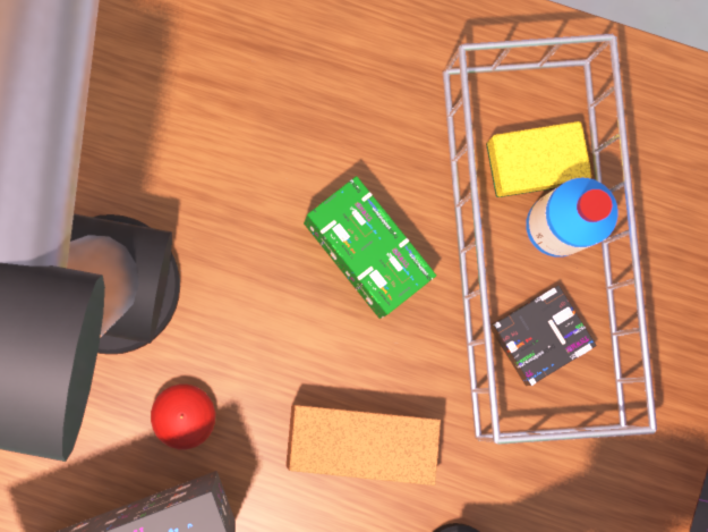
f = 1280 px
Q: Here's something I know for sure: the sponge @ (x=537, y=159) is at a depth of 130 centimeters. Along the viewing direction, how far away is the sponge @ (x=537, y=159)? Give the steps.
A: Distance from the camera = 130.0 cm (as stated)
So the depth is 130.0 cm.
